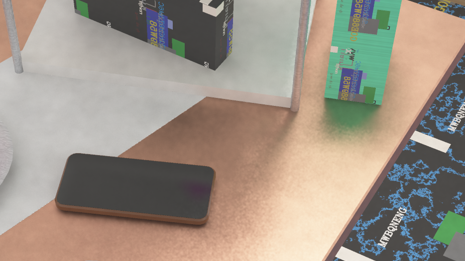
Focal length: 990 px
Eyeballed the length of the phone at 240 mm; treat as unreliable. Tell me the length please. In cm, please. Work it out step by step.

Distance: about 98.2 cm
Opposite edges: (60, 180), (212, 196)
Size in pixels = sqrt((212 - 60)^2 + (196 - 180)^2) = 153 px
Physical size = distance * size in pixels / focal length = 98.2 * 153 / 990 = 15.2 cm
